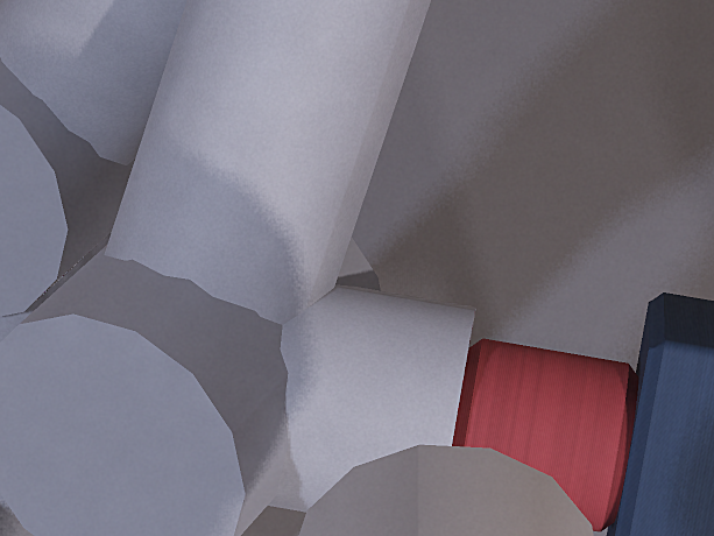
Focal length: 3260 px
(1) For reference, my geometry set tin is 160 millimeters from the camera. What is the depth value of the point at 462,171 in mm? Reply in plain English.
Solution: 1322 millimeters.
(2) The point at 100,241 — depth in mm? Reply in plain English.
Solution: Its depth is about 918 millimeters.
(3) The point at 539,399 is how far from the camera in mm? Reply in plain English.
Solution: The depth is 806 millimeters.
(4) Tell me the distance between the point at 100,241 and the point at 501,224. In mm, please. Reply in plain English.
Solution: My estimate is 391 millimeters.
